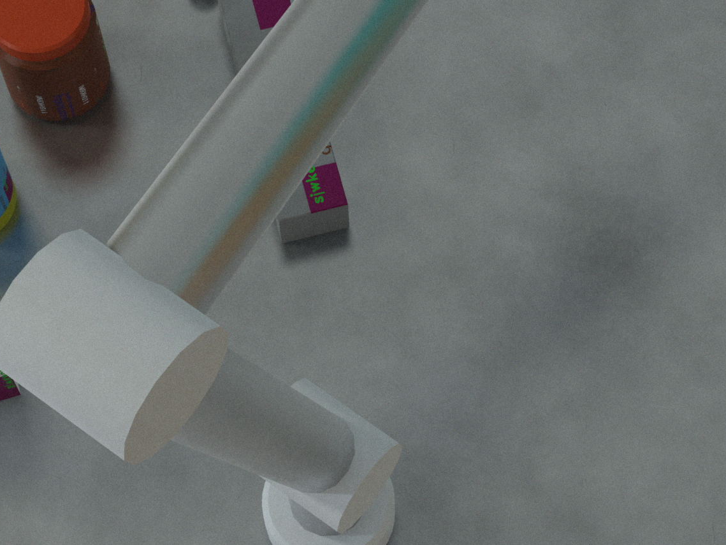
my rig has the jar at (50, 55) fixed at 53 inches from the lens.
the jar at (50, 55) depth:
53 inches.
